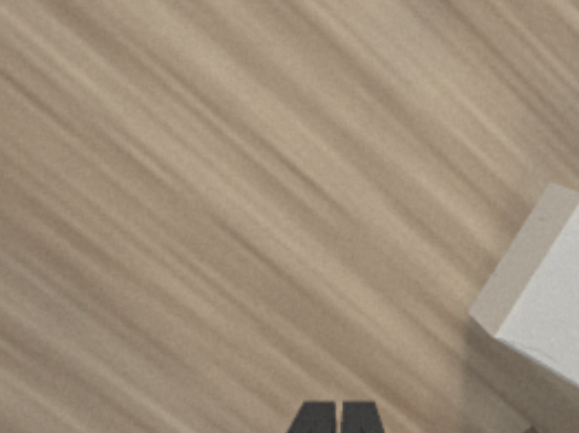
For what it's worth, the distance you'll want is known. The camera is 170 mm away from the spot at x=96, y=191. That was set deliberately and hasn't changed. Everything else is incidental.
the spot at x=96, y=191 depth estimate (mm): 170
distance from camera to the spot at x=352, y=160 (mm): 174
